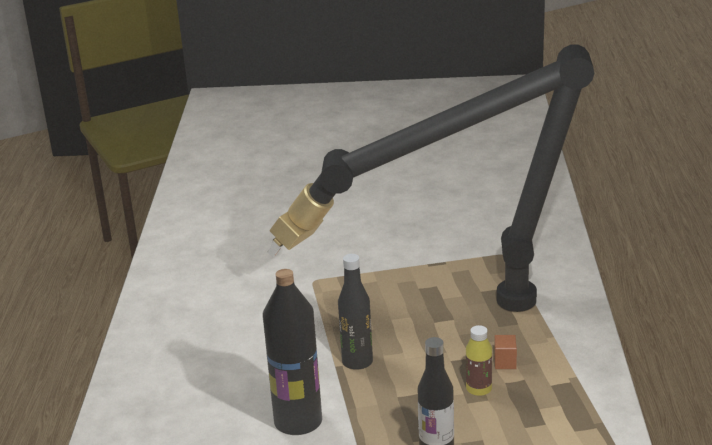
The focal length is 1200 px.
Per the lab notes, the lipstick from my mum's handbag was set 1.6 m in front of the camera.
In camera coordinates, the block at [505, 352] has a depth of 2.25 m.
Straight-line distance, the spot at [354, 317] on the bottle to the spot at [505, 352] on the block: 0.29 m.
